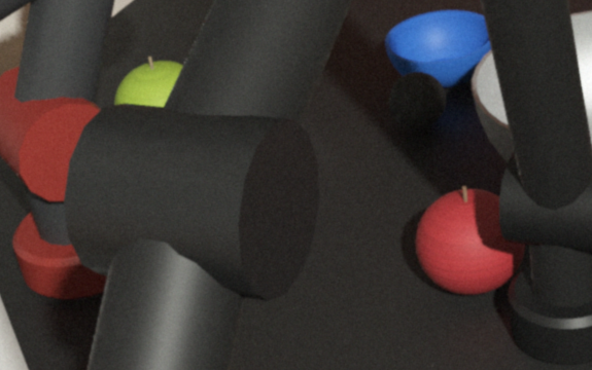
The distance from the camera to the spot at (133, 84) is 1.109 m.
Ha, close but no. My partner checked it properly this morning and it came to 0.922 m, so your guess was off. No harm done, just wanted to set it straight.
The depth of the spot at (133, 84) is 0.922 m.
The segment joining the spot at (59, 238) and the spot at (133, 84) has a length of 0.142 m.
